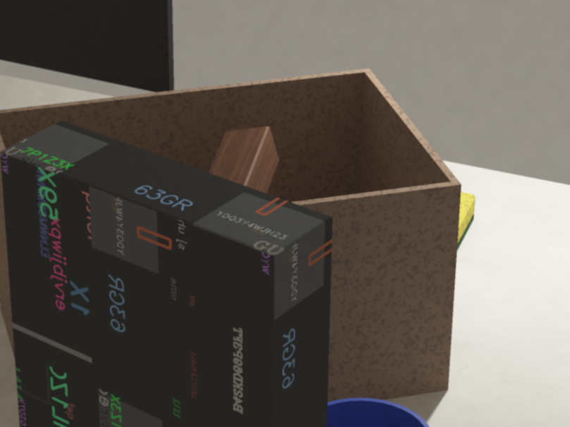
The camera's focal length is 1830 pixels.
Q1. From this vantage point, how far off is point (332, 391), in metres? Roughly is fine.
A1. Depth: 1.31 metres.

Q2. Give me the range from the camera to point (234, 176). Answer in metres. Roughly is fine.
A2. Estimated at 1.3 metres.

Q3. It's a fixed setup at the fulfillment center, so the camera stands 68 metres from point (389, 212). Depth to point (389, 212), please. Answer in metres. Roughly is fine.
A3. 68 metres can't be right. It looks like about 1.25 metres.

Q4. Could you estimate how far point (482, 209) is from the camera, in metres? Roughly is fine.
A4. Depth: 1.58 metres.

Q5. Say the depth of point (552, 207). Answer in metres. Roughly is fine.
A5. It's roughly 1.58 metres from the lens.

